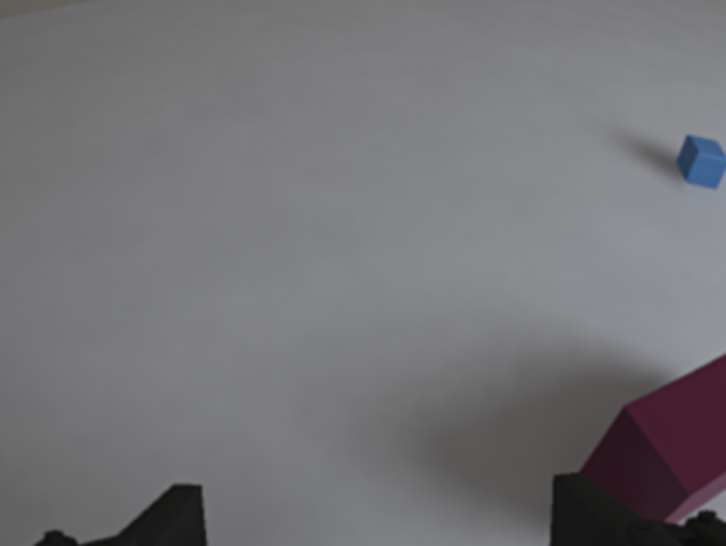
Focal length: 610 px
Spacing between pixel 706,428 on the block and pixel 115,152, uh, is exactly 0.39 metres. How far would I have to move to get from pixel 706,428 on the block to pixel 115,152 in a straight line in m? 0.39 metres.
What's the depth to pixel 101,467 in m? 0.233 metres.
